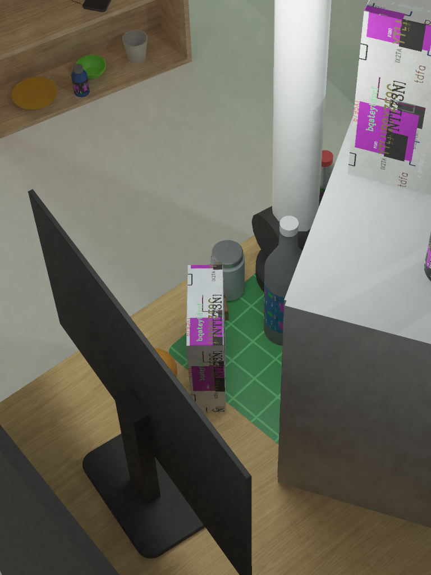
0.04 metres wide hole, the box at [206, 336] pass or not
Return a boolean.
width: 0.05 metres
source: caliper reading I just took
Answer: false
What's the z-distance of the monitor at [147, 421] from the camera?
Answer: That's 1.36 metres.
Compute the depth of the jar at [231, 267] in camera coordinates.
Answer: 1.66 metres from the camera.
